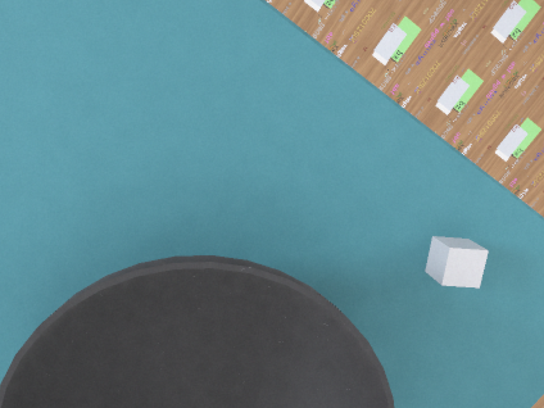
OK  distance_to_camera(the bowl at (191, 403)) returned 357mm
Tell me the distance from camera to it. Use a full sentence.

Seen from the camera, the bowl at (191, 403) lies at a depth of 357mm.

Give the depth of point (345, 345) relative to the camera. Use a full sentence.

Point (345, 345) sits 314mm from the camera.

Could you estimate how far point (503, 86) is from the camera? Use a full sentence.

In camera coordinates, point (503, 86) has a depth of 1359mm.

